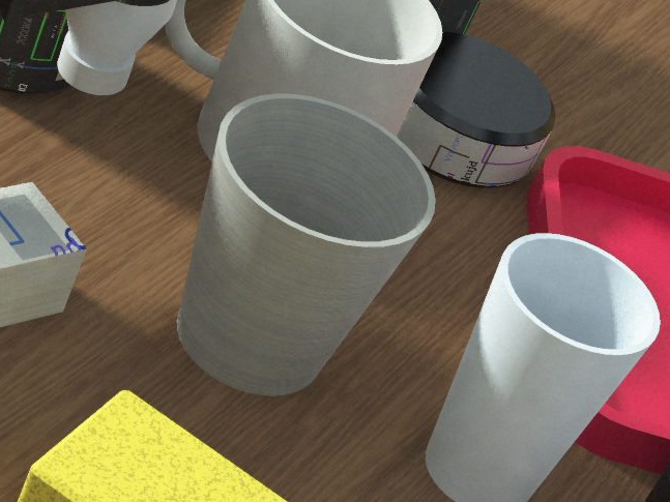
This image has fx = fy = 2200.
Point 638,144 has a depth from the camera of 115 cm.
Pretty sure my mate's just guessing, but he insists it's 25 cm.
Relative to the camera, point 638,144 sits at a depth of 115 cm.
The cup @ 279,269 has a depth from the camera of 85 cm.
